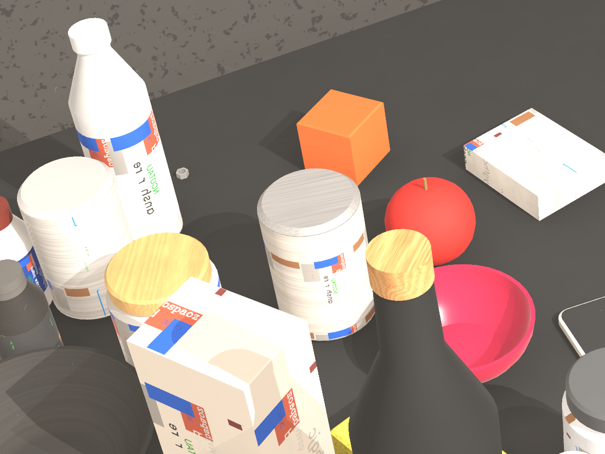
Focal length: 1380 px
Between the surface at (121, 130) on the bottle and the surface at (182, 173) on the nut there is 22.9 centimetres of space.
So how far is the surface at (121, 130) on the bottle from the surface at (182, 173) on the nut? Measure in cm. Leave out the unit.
22.9
